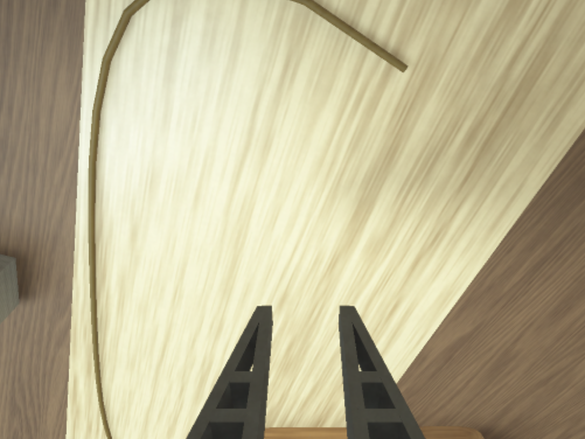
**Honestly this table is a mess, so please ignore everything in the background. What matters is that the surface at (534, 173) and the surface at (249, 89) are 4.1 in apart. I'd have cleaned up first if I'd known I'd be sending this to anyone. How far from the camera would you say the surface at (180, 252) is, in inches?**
The depth is 6.5 in.

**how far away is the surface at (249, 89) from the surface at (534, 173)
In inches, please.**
4.1 in

